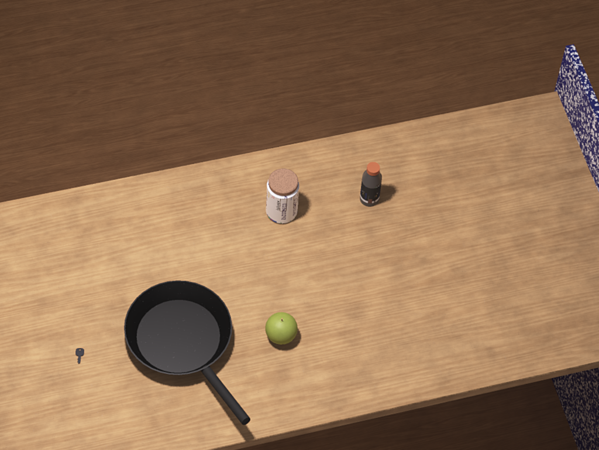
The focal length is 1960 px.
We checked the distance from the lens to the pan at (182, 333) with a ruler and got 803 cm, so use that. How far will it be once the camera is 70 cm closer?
That comes to 733 cm.
